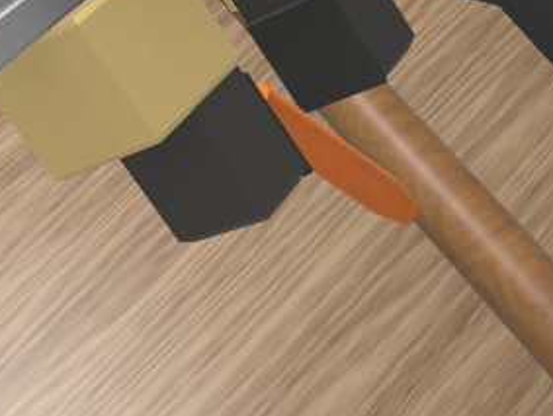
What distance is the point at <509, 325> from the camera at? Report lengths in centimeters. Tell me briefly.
The point at <509, 325> has a depth from the camera of 41 centimetres.
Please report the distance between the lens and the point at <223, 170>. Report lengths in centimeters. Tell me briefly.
The distance from the camera to the point at <223, 170> is 20 centimetres.
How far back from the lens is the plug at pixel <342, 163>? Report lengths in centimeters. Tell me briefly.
Relative to the camera, the plug at pixel <342, 163> sits at a depth of 23 centimetres.
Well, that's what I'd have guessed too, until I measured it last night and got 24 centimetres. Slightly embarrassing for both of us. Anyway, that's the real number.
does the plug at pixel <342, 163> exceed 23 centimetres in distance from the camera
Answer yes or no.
Yes
